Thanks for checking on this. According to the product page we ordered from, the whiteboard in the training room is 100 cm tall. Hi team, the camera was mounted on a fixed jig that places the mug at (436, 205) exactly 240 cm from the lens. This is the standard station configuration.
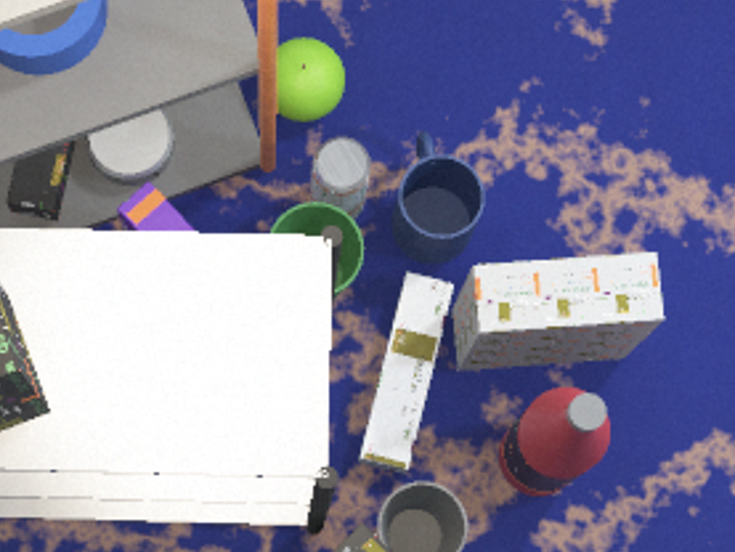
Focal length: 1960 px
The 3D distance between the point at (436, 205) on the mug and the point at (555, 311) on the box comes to 32 cm.
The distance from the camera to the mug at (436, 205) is 240 cm.
